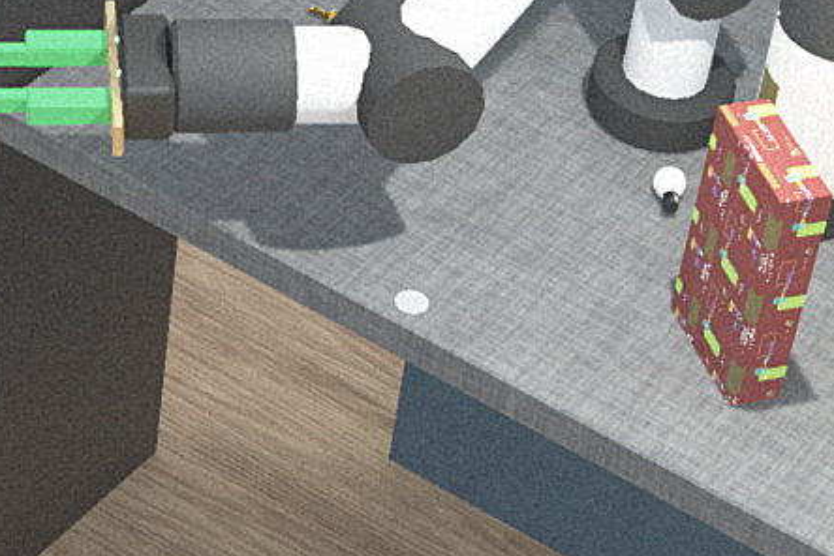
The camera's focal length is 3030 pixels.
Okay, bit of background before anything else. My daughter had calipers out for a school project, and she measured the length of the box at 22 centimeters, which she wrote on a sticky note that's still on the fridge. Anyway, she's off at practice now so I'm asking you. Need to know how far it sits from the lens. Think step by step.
Physical size = 22.0 cm, as given
Opposite edges: (719, 389), (782, 120)
Apparent size = √((782 - 719)² + (389 - 120)²) = 276 px
Distance = focal length · physical size / apparent size = 3030 · 22.0 / 276 = 241.5 cm
